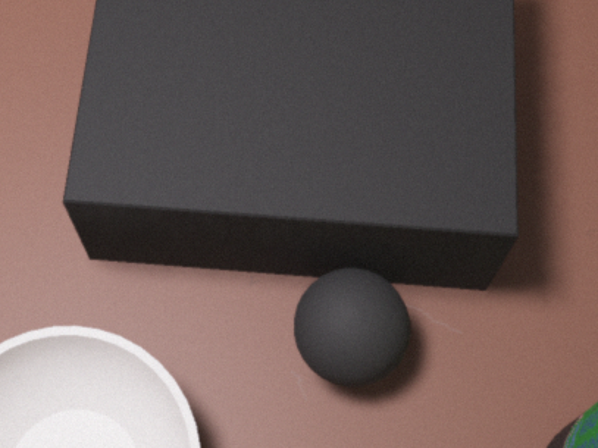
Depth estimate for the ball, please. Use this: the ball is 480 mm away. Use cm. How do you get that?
Distance ≈ 48.0 cm (your figure)
There's nothing to calculate: the depth is 48.0 cm.
